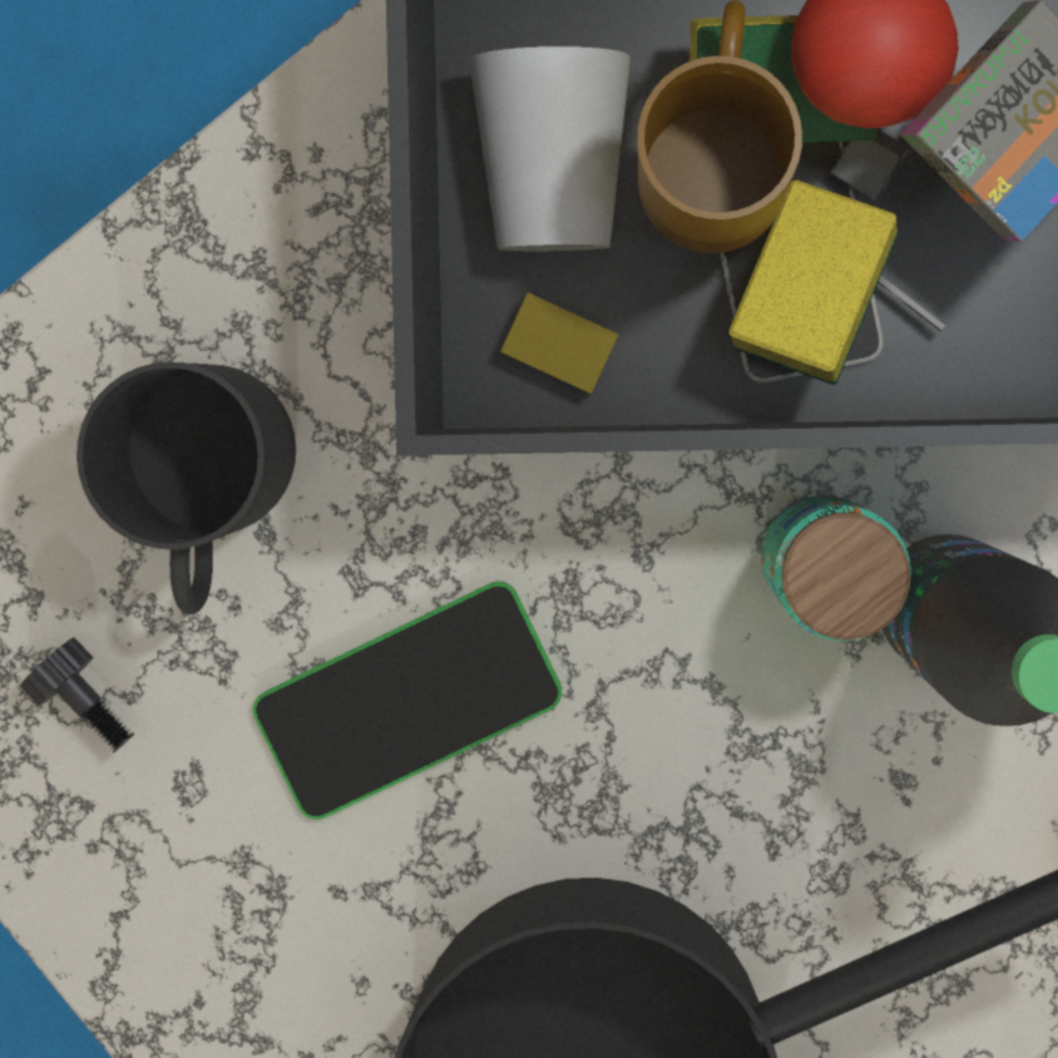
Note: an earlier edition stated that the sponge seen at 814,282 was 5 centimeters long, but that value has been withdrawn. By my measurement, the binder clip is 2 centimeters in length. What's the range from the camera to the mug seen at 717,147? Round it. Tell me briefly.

The depth is 111 centimeters.

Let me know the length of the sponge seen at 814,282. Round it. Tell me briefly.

Roughly 9 centimeters.

